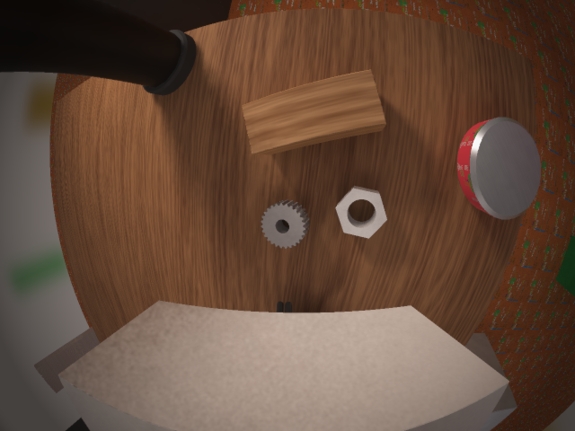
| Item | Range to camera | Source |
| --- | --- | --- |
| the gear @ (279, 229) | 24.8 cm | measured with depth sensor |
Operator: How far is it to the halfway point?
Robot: That would be 12.4 cm.
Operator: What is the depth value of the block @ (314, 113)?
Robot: The depth is 17.8 cm.
